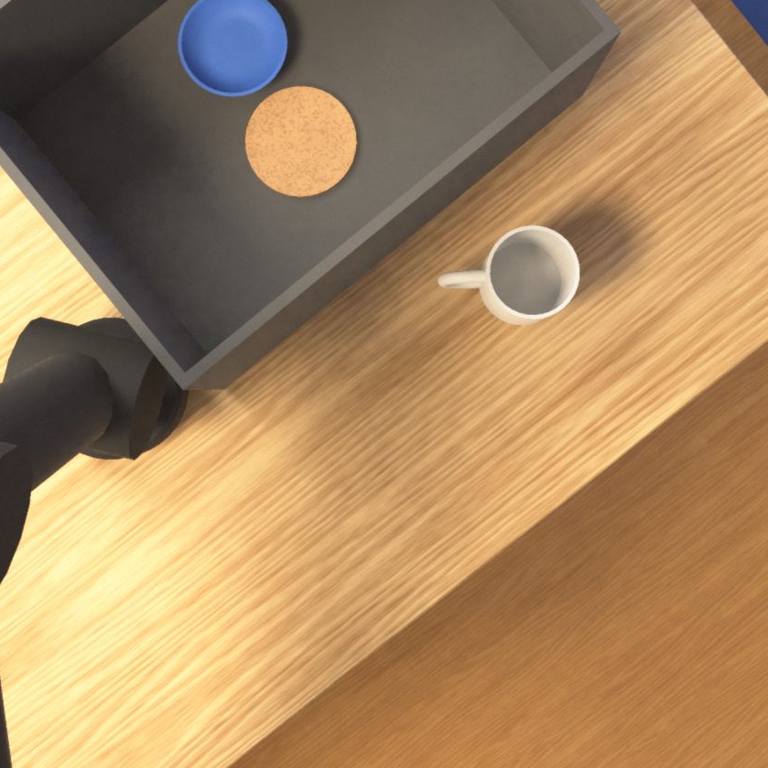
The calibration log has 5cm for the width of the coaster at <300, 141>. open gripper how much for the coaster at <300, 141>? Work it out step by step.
Real size = 5.0 cm (given)
So the width is 5.0 cm.
